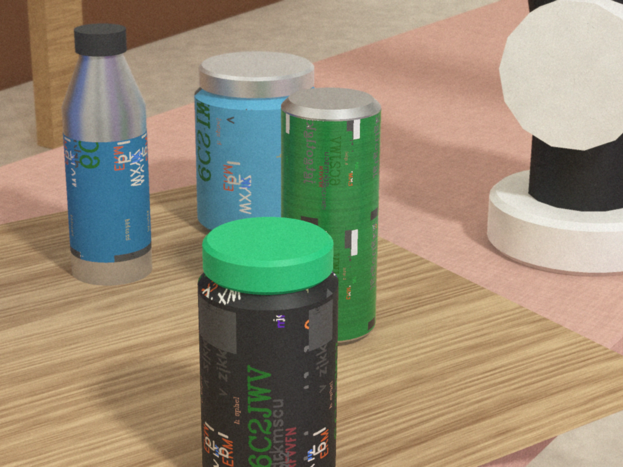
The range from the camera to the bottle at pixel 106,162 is 77 cm.
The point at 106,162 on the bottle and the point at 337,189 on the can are 16 cm apart.
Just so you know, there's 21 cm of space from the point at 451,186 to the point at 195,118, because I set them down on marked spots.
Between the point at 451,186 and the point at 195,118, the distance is 21 cm.
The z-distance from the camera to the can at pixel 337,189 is 66 cm.
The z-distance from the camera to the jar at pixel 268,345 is 52 cm.
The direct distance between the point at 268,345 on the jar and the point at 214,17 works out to 444 cm.
